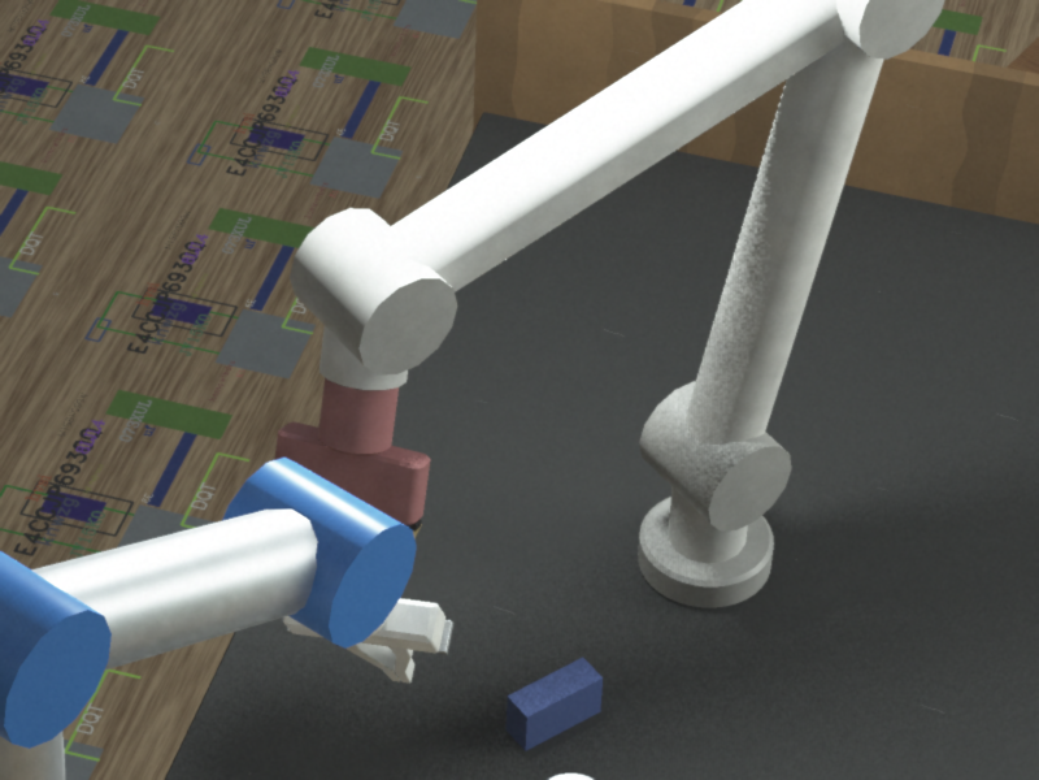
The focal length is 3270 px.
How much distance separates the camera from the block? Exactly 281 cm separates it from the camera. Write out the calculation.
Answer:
Depth ≈ 281.0 cm (from the question)
So the depth is 281.0 cm.
